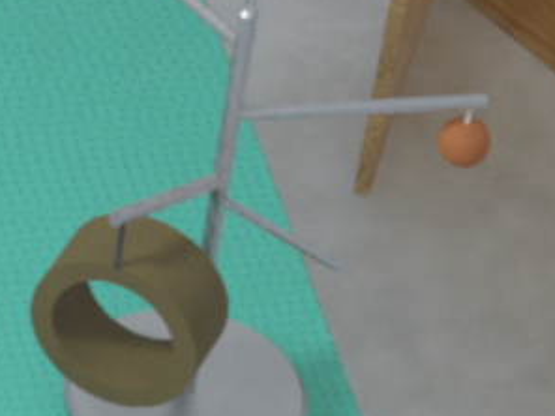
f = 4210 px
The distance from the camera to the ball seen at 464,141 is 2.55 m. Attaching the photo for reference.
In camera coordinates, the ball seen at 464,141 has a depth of 2.55 m.
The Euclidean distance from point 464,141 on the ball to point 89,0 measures 0.49 m.
